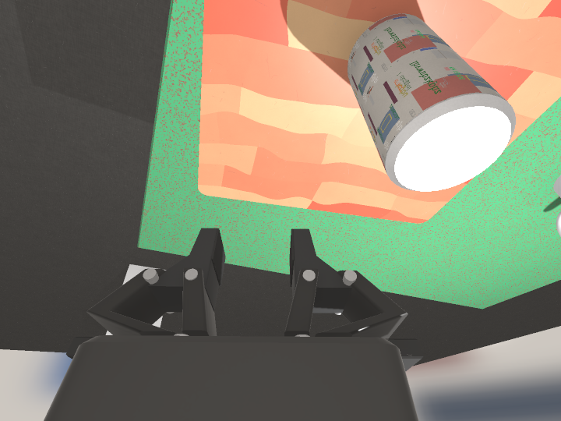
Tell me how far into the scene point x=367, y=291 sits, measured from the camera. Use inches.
About 3.9 inches.

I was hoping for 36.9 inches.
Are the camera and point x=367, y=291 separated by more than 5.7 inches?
Nope.

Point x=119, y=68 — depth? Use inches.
About 35.2 inches.

